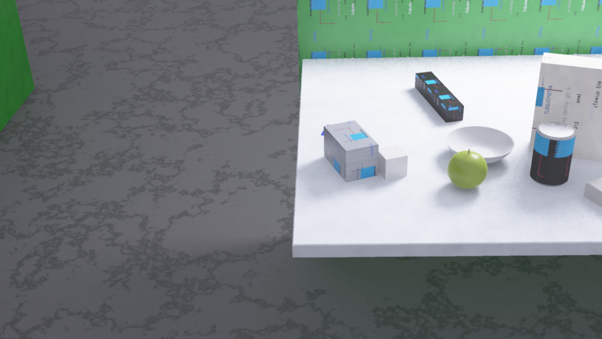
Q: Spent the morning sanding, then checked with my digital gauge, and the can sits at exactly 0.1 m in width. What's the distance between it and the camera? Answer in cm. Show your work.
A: Physical span ≈ 10.0 cm, as given
Endpoints: (533, 150), (571, 157)
Span in pixels = √((571 - 533)² + (157 - 150)²) = 39 px
Focal length ≈ 760 px
Depth = focal length × physical span / span in pixels = 760 × 10.0 / 39 = 194.9 cm
